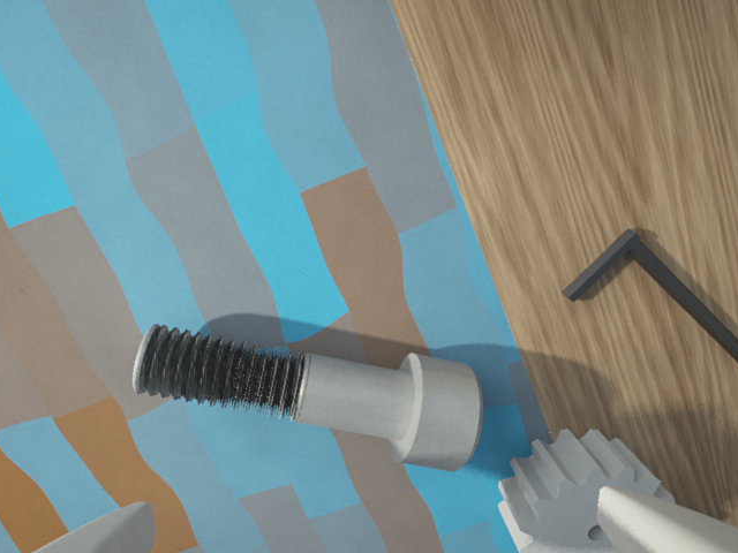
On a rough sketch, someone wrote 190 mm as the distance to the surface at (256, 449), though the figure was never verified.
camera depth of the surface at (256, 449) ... 156 mm.
